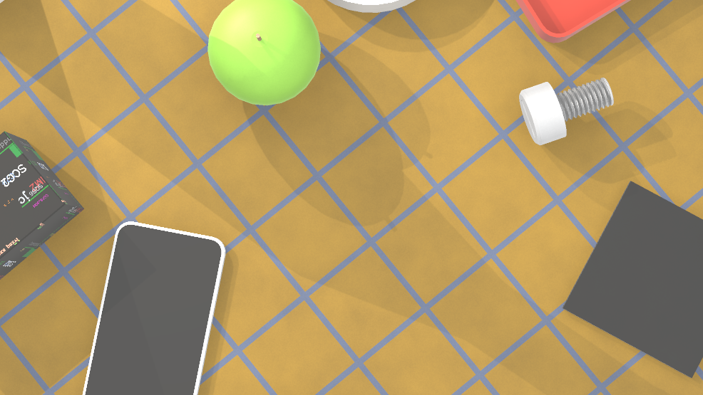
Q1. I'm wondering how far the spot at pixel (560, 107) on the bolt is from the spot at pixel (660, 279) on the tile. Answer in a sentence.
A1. Between the spot at pixel (660, 279) on the tile and the spot at pixel (560, 107) on the bolt, the distance is 13.4 cm.

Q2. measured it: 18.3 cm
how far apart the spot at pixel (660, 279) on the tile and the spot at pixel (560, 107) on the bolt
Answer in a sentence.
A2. Taking depth into account, the spot at pixel (660, 279) on the tile and the spot at pixel (560, 107) on the bolt are 18.3 cm apart.

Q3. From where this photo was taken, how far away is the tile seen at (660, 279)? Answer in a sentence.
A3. The z-distance from the camera to the tile seen at (660, 279) is 112.7 cm.

